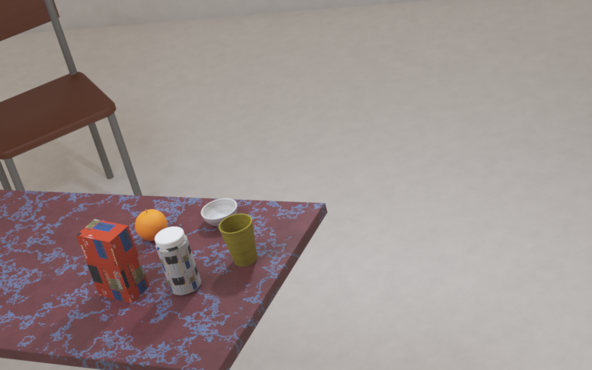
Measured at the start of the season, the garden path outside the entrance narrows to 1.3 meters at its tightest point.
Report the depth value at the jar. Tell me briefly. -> Roughly 2.5 meters.
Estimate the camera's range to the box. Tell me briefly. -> 2.52 meters from the camera.
